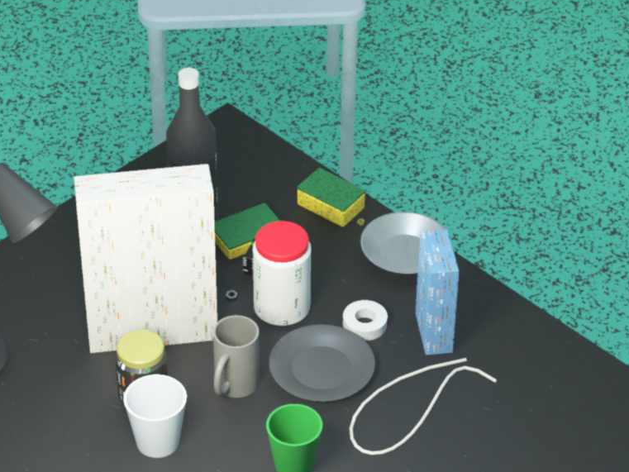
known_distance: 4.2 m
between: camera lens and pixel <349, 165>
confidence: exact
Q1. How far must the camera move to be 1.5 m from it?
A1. 2.7 m

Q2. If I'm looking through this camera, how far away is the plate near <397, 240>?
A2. Approximately 3.23 m

